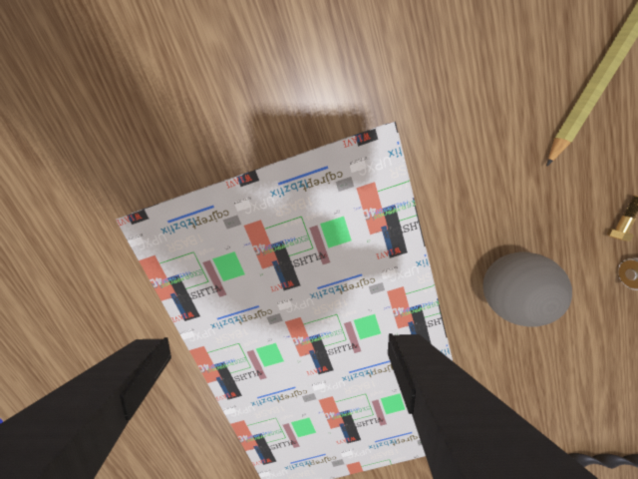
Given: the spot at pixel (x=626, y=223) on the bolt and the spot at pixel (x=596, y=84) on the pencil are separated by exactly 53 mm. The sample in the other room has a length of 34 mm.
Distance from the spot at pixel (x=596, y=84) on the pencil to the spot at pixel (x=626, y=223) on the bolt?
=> 53 mm
